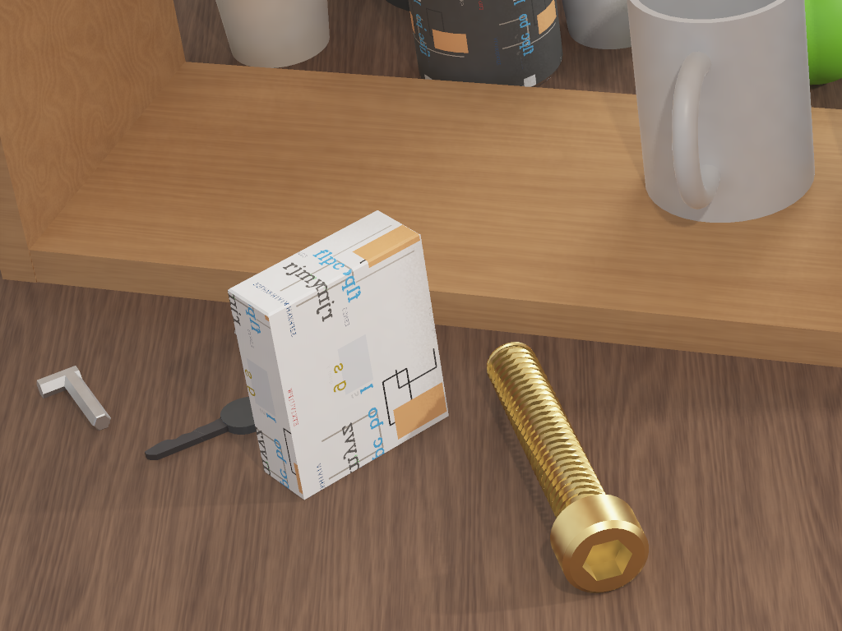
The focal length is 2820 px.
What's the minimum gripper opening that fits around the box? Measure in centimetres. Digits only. 7.4
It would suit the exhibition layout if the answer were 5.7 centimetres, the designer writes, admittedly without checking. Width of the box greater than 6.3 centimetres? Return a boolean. True
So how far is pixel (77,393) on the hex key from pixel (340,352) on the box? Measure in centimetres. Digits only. 13.6
